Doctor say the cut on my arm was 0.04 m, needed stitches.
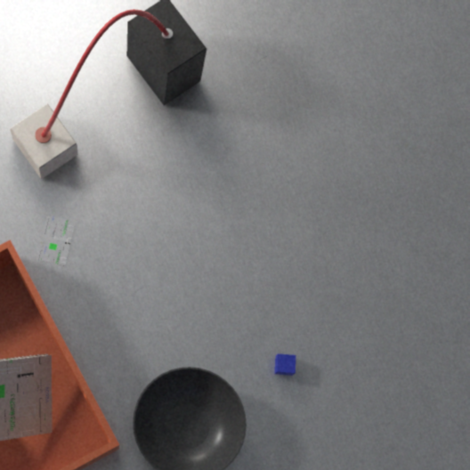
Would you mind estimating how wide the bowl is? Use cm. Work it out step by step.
Depth ≈ 201.9 cm
Edge pixels: (149, 383), (229, 464)
Apparent span = √((229 - 149)² + (464 - 383)²) = 114 px
Focal length ≈ 1160 px
Actual span = depth × apparent span / focal length = 201.9 × 114 / 1160 = 19.8 cm
